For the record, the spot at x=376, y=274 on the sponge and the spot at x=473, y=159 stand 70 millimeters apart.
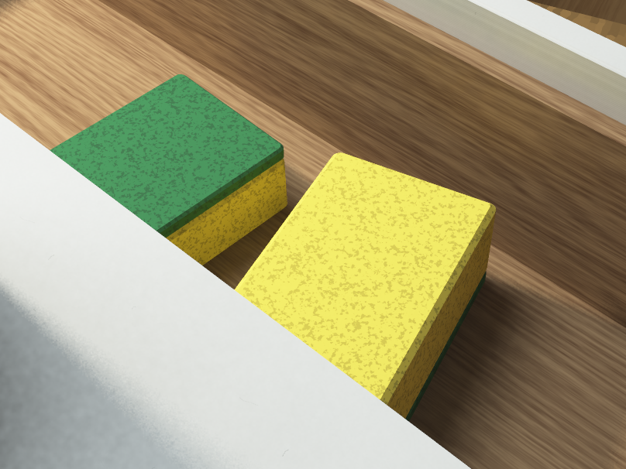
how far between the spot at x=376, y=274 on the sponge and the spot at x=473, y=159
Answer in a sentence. It comes to 70 millimeters.
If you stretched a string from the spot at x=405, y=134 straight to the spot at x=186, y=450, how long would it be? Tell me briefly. Straight line: 210 millimeters.
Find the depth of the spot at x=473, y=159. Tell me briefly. Depth: 385 millimeters.
